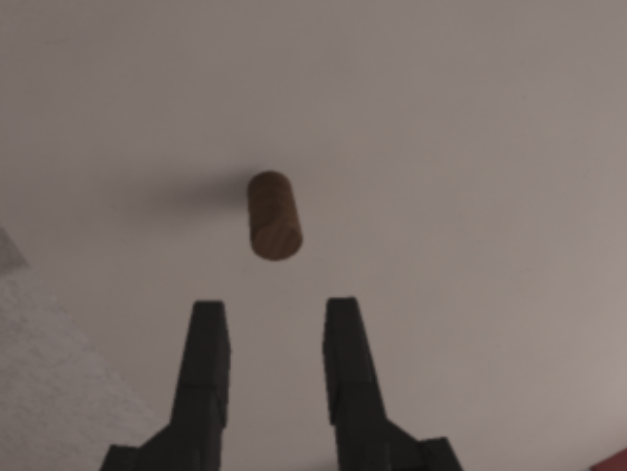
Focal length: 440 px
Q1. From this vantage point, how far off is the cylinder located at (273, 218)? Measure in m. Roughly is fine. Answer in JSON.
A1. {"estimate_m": 0.18}

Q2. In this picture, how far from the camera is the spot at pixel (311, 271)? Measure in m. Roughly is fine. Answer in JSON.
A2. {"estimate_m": 0.26}

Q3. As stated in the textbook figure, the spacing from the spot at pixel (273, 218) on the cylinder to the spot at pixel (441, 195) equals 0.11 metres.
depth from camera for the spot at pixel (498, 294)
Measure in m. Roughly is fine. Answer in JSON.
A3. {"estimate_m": 0.31}

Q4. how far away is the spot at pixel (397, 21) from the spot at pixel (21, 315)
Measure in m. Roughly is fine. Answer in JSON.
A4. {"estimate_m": 1.52}

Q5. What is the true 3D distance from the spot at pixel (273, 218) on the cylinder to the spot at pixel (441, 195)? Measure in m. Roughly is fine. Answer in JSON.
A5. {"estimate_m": 0.11}

